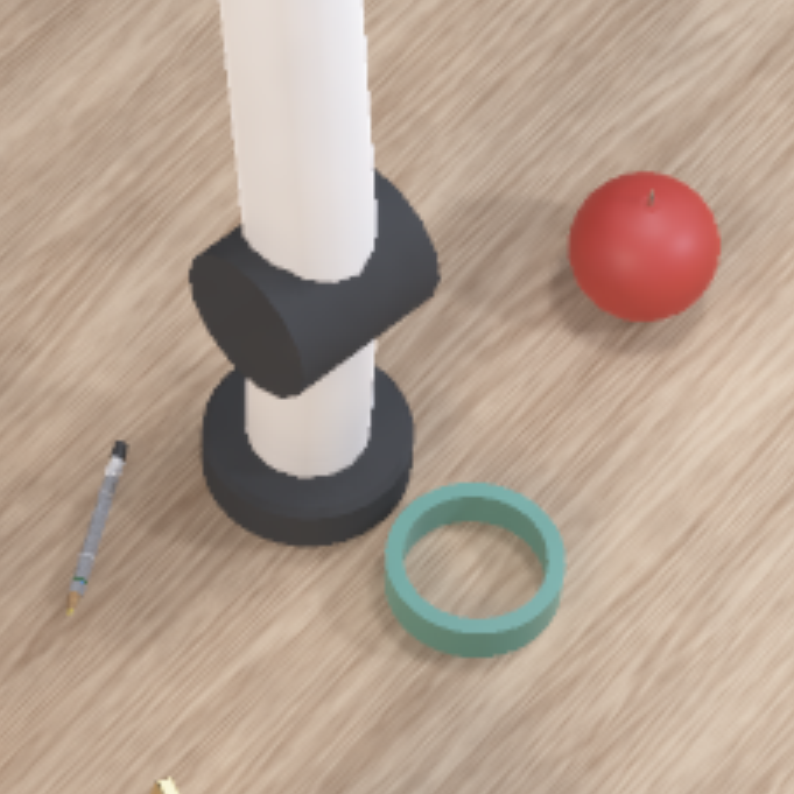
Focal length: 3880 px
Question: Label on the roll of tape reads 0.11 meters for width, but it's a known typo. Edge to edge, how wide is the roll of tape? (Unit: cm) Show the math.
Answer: Distance ≈ 202.4 cm
Edge pixels: (386, 570), (561, 570)
Size in the image = 561 - 386 = 175 px
Real size = distance * size in the image / focal length = 202.4 * 175 / 3880 = 9.1 cm
